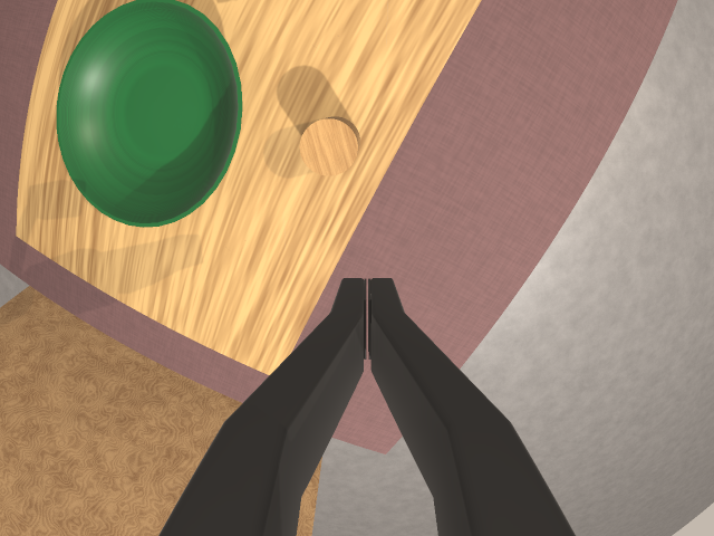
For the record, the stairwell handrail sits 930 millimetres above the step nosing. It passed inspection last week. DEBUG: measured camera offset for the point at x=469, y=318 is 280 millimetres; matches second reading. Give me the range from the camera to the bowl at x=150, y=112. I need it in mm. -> 219
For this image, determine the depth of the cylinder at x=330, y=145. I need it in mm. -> 197
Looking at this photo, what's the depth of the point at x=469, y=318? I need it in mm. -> 280
